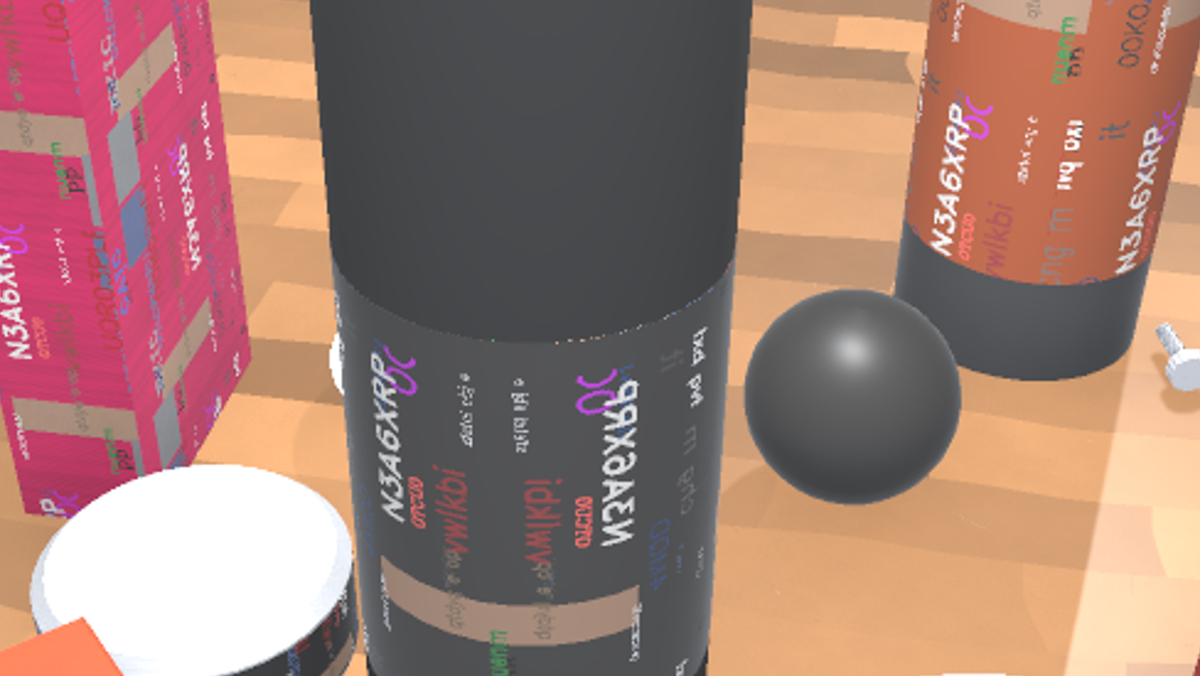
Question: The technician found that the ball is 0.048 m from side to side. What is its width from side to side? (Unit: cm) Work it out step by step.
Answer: Real size = 4.8 cm, as given
There's nothing to calculate: the width is 4.8 cm.
